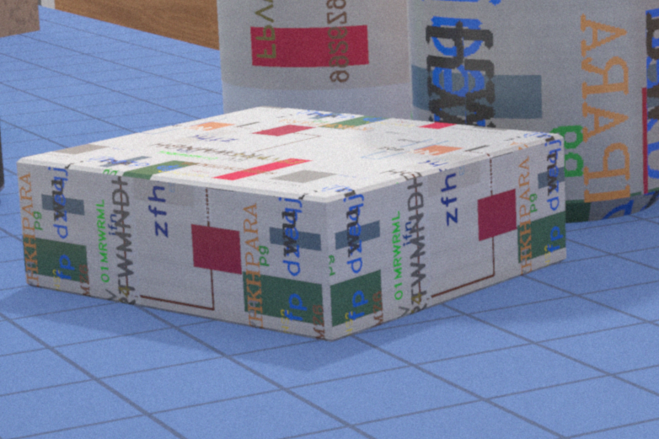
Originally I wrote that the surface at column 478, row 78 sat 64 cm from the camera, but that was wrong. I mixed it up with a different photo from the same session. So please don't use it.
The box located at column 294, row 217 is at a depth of 40.1 cm.
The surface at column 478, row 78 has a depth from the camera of 48.6 cm.
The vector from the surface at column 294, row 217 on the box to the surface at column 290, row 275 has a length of 1.2 cm.
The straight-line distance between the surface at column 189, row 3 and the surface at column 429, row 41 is 107.4 cm.
